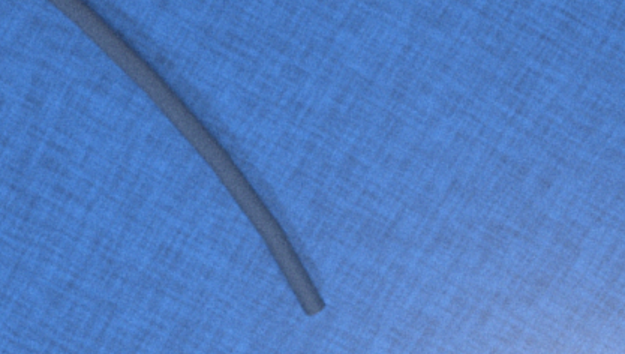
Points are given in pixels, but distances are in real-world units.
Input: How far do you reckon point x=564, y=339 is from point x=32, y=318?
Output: Approximately 0.16 m.
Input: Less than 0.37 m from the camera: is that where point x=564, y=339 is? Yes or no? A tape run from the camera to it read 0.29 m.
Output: Yes
